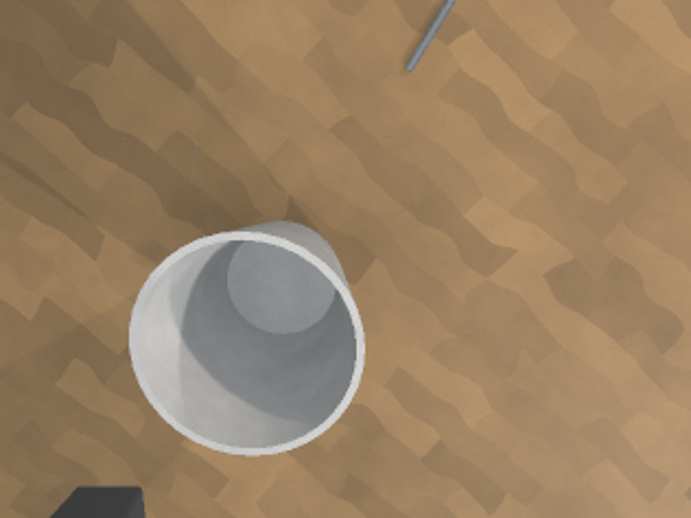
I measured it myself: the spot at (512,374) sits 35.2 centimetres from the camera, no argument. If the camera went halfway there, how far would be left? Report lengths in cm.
17.6 centimetres
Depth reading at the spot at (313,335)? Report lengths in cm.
33.4 centimetres
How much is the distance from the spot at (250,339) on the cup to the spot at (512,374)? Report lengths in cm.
13.6 centimetres
